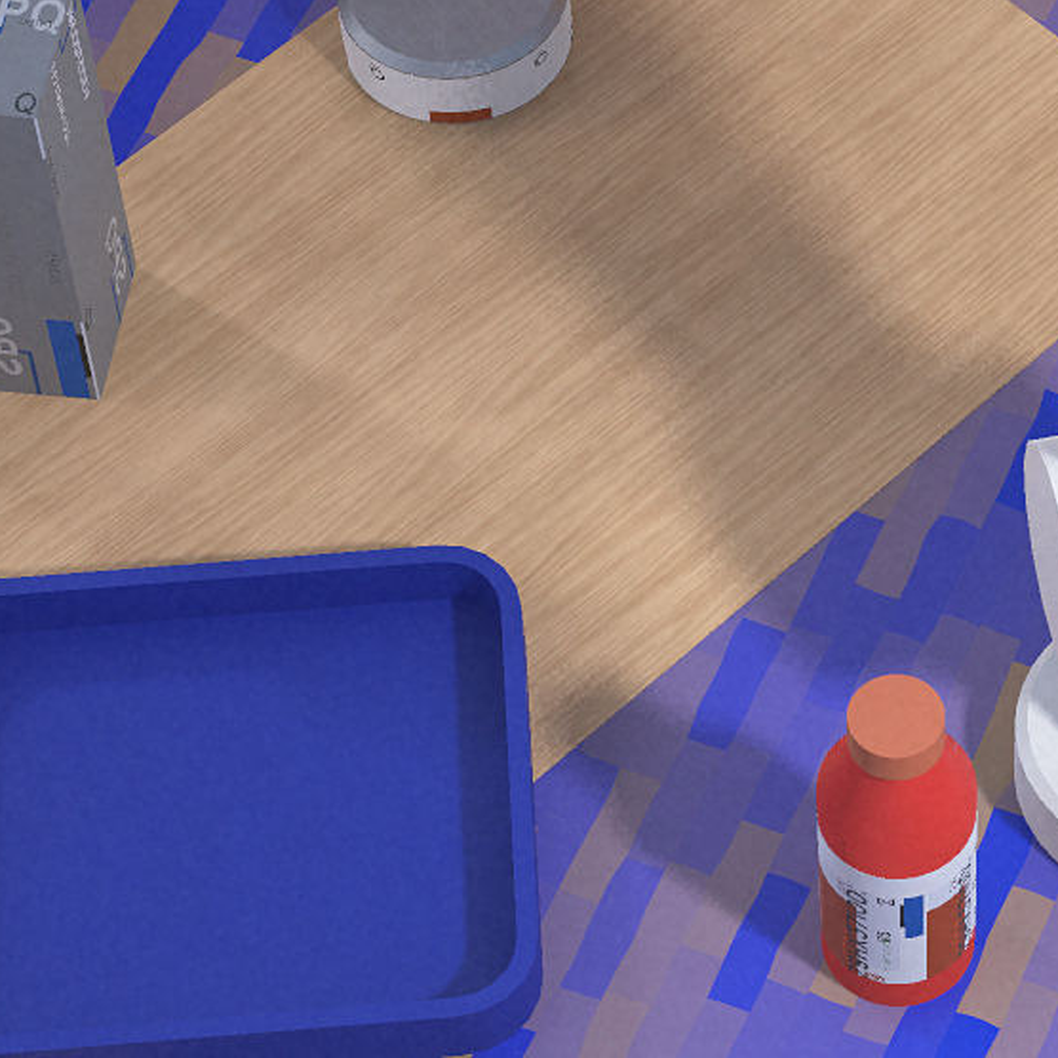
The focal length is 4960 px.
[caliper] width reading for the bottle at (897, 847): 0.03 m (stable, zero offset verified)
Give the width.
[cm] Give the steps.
Real size ~ 3.0 cm (from the question)
So the width is 3.0 cm.
